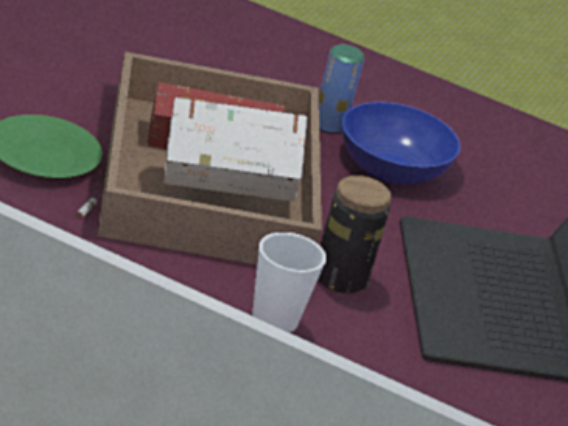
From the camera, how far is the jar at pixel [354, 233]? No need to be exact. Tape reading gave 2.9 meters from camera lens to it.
2.9 meters
